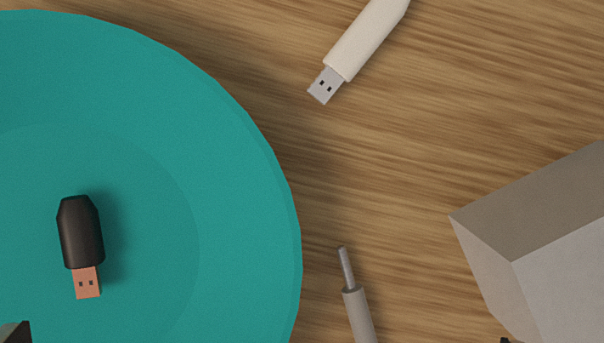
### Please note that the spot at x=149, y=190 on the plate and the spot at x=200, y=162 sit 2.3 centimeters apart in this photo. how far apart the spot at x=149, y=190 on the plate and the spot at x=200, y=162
2.3 centimeters.

